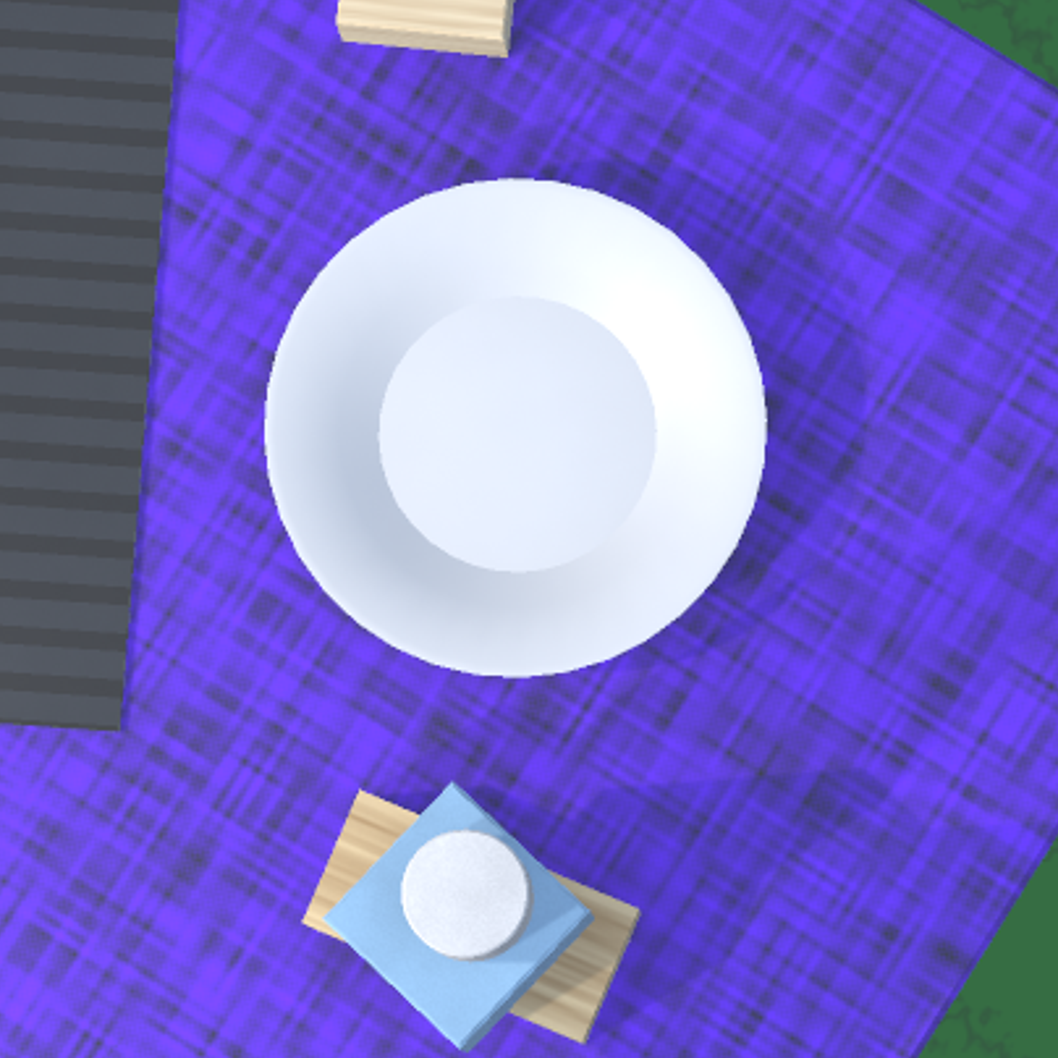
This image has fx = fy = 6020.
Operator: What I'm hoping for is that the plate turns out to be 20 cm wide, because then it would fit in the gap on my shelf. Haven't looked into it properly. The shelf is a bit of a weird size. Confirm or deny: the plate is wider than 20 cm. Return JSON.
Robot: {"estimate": false}
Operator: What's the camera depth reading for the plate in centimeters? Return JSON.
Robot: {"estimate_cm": 175}
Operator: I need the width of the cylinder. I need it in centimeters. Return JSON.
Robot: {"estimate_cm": 4}
